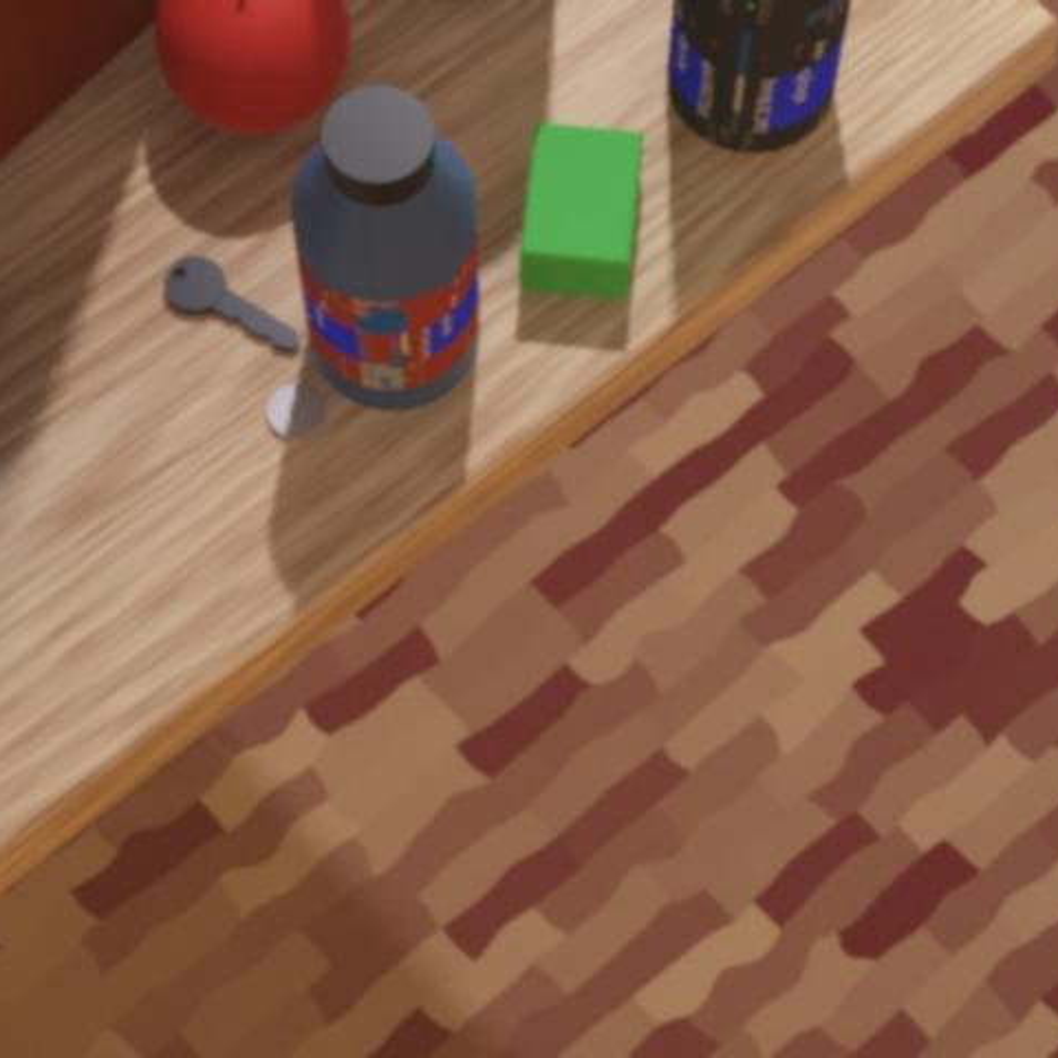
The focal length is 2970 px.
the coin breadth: 0.7 inches
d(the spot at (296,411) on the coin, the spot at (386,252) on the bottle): 3.7 inches
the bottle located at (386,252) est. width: 2 inches
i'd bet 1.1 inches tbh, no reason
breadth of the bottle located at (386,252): 2 inches
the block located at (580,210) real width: 1.3 inches
